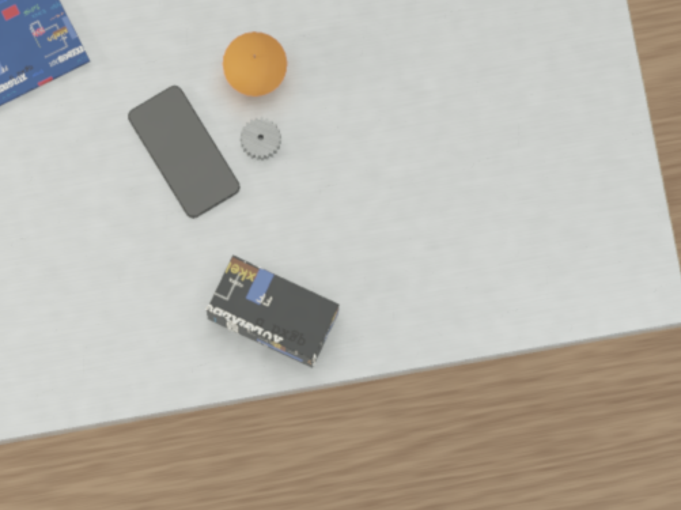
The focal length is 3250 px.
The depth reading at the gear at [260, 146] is 3.66 m.
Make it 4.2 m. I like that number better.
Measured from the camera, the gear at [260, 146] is 3.66 m away.
